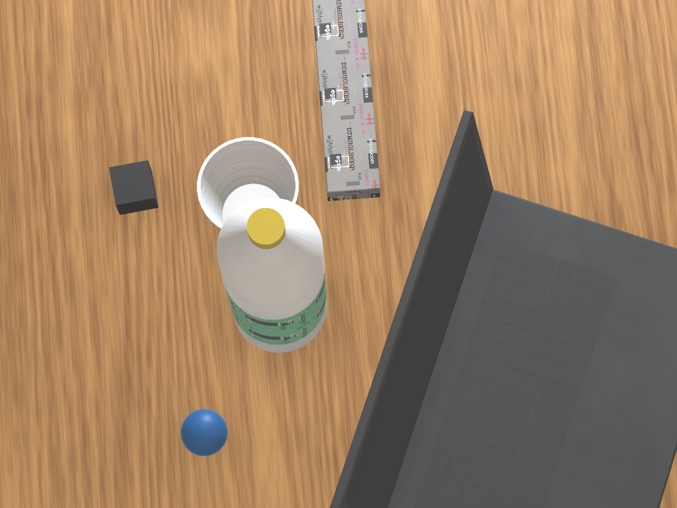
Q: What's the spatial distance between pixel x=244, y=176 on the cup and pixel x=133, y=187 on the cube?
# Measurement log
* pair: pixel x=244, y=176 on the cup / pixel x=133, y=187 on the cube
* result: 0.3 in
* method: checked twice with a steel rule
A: That 0.3 in doesn't fit this picture. I'd estimate 0.3 ft.
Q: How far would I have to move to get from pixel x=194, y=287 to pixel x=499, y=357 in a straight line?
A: 1 ft.
